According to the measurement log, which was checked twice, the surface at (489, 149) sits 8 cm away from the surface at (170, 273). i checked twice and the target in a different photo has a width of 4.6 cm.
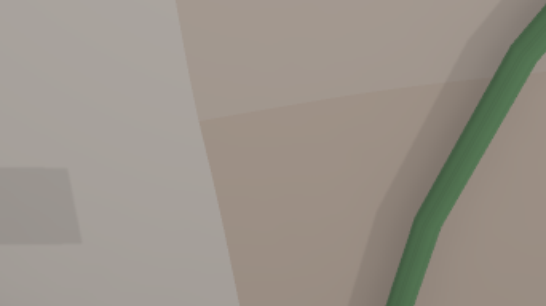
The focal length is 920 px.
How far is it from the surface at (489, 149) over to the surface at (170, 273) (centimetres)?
8 cm

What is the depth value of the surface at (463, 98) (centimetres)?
19.6 cm

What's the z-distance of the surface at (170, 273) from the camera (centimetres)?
21.8 cm

